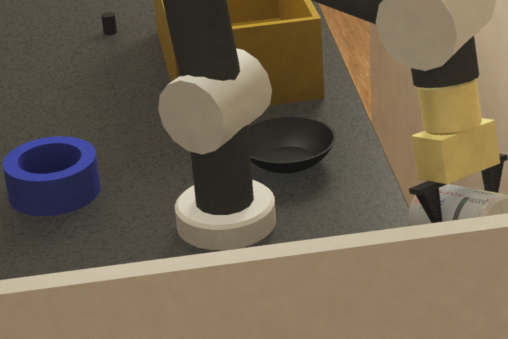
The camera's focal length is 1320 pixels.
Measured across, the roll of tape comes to 0.11 m.
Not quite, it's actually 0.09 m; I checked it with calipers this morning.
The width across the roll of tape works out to 0.09 m.
